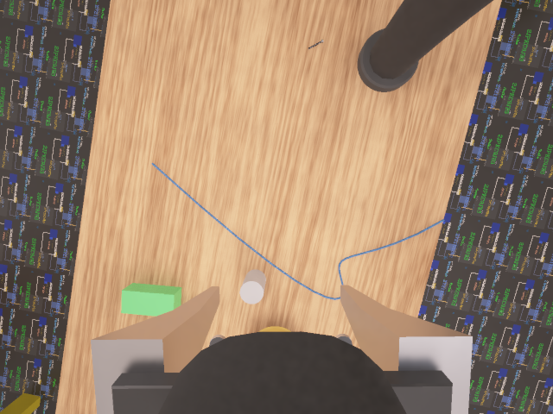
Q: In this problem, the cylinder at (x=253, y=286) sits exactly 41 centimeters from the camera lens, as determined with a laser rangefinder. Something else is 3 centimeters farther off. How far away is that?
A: 44 centimeters
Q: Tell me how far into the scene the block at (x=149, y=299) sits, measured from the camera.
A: 44.1 centimeters
